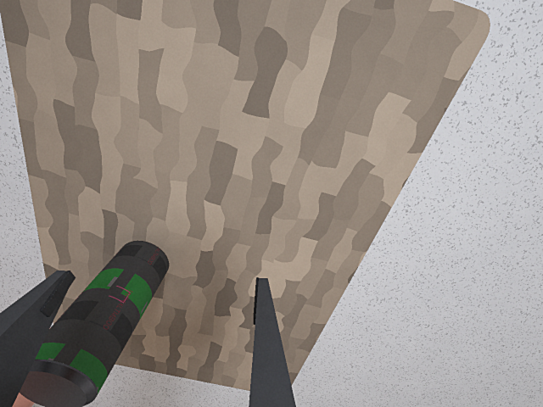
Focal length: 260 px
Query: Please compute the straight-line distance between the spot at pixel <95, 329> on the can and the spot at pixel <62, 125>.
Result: About 6.7 in.
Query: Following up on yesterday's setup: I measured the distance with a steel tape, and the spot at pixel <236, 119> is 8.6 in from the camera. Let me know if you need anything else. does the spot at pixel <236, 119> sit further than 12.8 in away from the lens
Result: No.
